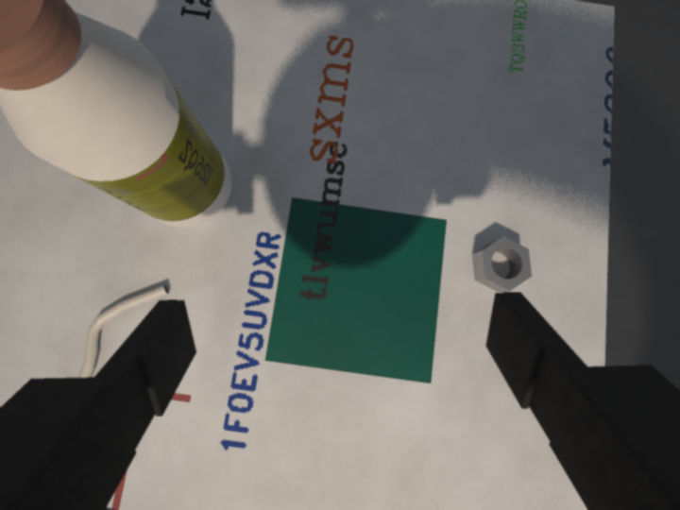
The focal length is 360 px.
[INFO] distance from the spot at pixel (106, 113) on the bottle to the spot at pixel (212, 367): 13.3 cm
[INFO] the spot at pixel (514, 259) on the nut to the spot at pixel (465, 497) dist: 12.8 cm
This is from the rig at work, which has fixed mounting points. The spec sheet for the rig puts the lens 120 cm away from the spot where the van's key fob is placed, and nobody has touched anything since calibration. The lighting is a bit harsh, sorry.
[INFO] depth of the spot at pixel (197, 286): 20 cm
